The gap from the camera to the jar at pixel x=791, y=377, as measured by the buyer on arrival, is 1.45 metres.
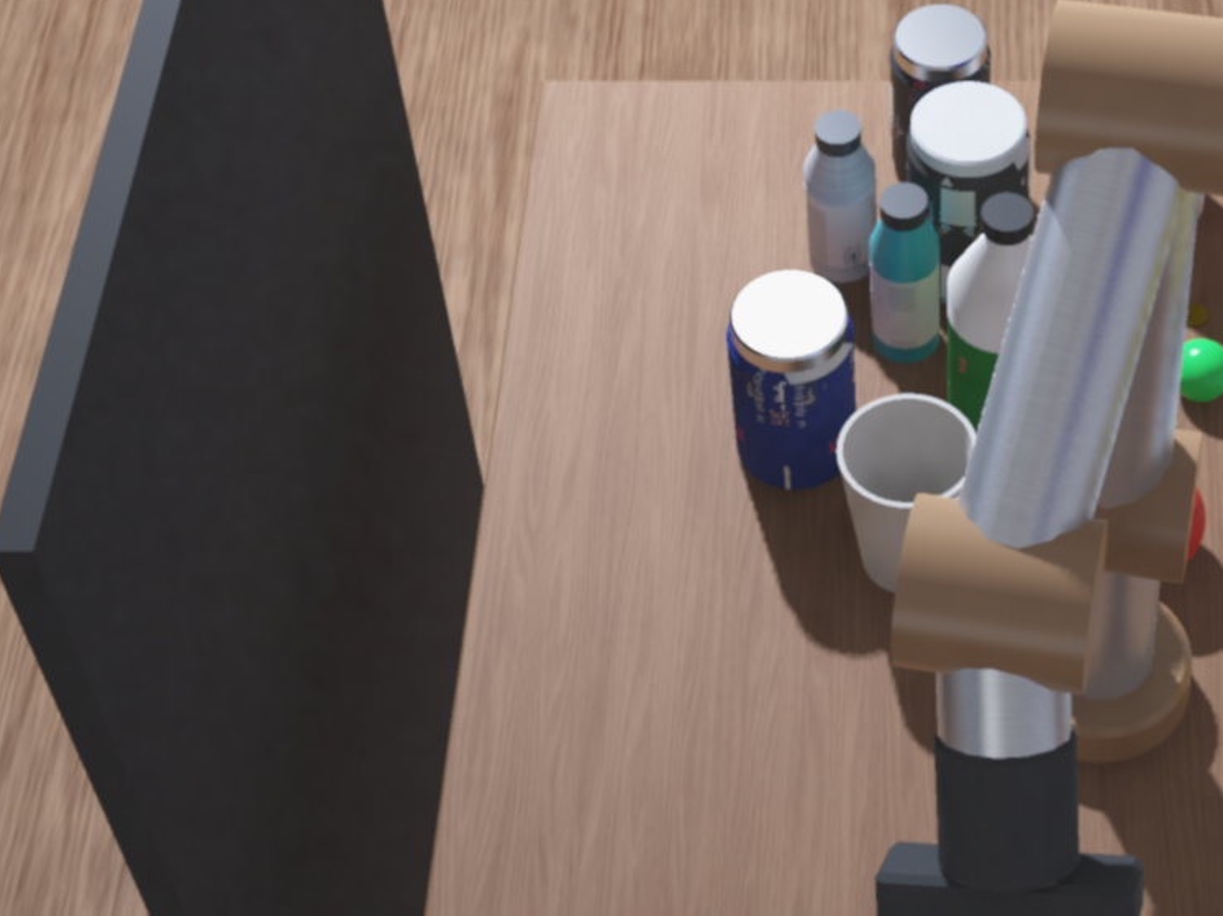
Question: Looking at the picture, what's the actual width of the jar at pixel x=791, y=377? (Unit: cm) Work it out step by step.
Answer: Distance: about 145.0 cm (as stated)
Endpoints: (731, 382), (854, 377)
Size in pixels = sqrt((854 - 731)^2 + (382 - 377)^2) = 123 px
Focal length: about 2800 px
Real size = distance * size in pixels / focal length = 145.0 * 123 / 2800 = 6.4 cm
